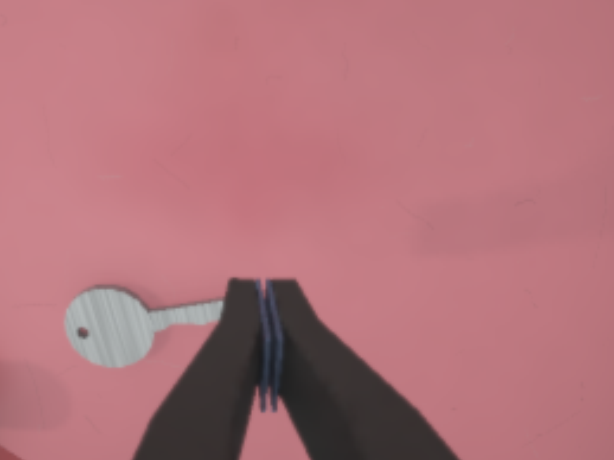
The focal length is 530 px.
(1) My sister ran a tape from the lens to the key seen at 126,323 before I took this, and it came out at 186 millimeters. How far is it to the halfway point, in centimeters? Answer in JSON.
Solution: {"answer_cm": 9.3}
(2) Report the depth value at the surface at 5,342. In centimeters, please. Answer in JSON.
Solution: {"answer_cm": 18.6}
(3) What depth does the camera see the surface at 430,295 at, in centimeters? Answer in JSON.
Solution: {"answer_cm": 20.6}
